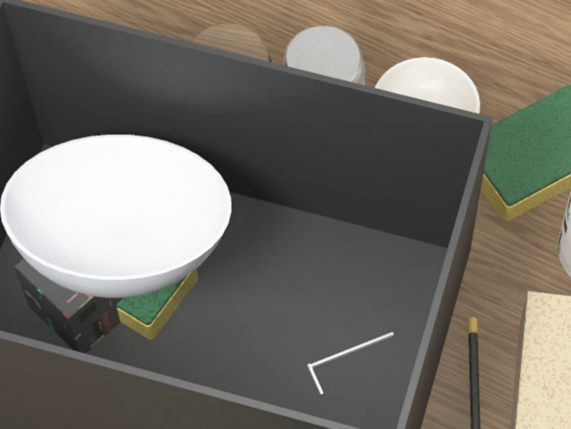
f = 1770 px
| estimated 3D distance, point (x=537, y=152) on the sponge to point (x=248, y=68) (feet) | 1 |
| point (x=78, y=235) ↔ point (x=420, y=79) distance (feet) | 1.1 |
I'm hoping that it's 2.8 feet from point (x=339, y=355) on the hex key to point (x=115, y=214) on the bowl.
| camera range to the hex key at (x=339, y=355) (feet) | 4.7 |
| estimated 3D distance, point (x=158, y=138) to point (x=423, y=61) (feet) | 0.8 |
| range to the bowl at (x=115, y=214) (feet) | 4.6 |
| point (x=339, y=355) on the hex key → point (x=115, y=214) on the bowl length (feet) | 0.7 |
